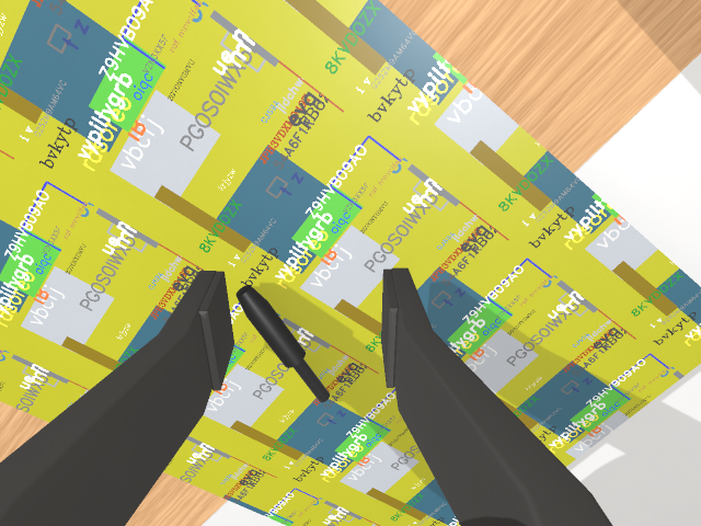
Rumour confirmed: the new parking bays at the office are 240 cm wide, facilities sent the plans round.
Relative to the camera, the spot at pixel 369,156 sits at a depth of 12.5 cm.
